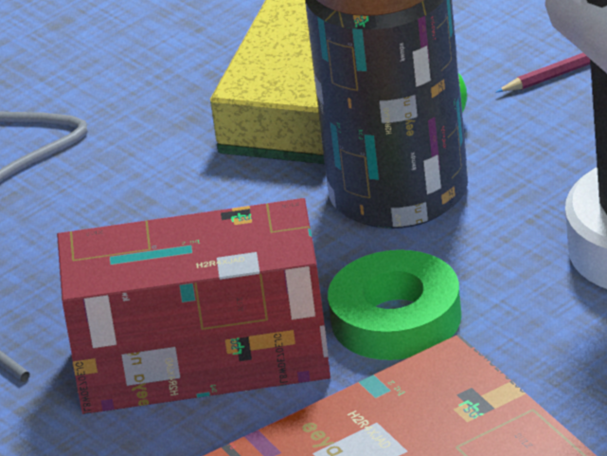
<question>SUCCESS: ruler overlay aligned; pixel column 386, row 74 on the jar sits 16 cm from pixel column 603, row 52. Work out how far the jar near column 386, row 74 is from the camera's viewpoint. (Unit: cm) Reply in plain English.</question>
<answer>The z-distance from the camera to the jar near column 386, row 74 is 217 cm.</answer>
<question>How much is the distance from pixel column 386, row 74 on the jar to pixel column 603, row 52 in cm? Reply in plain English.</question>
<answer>Taking depth into account, pixel column 386, row 74 on the jar and pixel column 603, row 52 are 16 cm apart.</answer>
